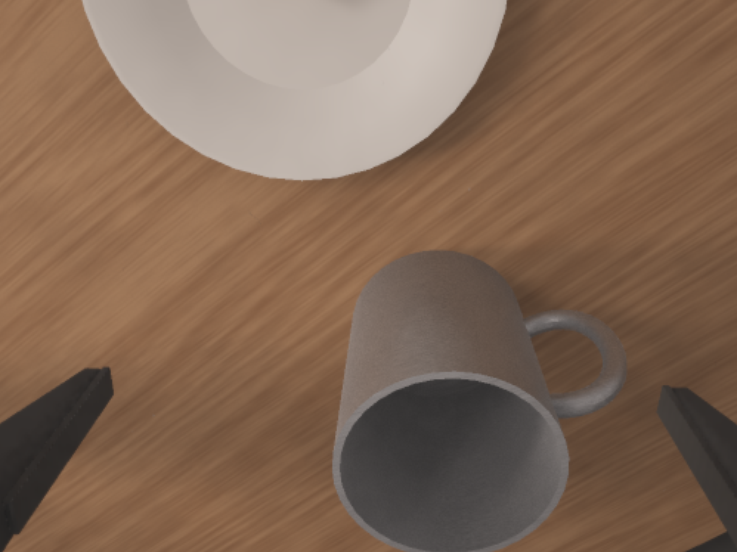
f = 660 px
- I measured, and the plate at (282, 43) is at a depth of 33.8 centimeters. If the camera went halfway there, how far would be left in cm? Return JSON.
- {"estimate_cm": 16.9}
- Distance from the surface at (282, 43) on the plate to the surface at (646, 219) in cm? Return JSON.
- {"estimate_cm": 22.6}
